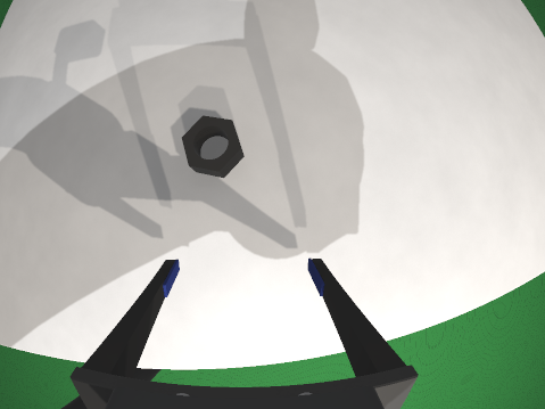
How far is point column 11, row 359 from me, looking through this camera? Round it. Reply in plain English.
Estimated at 95 cm.
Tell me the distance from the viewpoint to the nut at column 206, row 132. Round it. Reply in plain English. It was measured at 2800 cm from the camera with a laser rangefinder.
I think there's been a mix-up: it looks like 19 cm, not 2800 cm.
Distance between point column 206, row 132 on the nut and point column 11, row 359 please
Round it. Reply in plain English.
Roughly 198 cm in a straight line.
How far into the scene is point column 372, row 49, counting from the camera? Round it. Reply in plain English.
Estimated at 22 cm.
